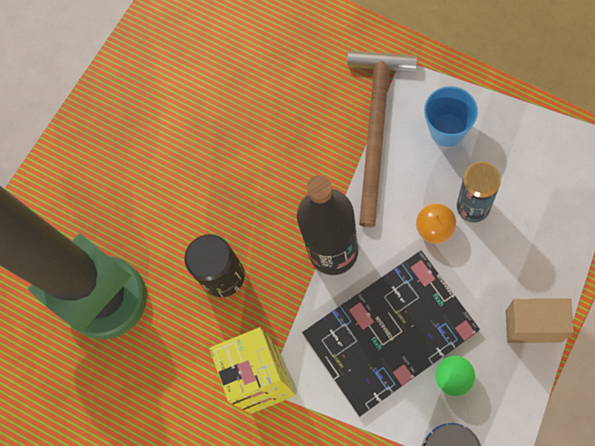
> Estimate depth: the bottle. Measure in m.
1.122
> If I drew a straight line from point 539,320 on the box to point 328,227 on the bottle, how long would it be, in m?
0.328
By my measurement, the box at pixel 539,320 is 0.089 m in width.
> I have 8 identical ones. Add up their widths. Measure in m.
0.712
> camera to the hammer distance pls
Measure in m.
1.318
